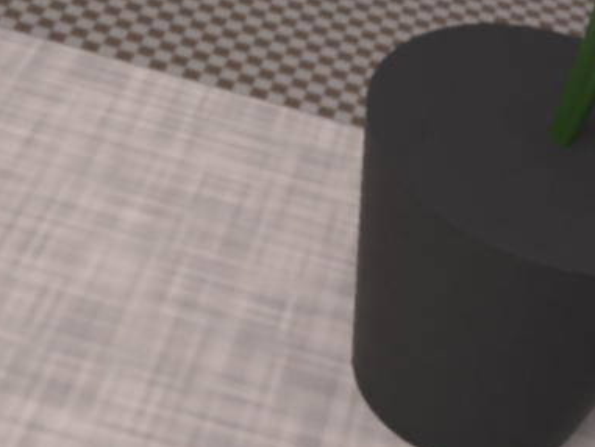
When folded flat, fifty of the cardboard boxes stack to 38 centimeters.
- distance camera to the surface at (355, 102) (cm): 191
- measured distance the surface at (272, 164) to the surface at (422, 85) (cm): 10
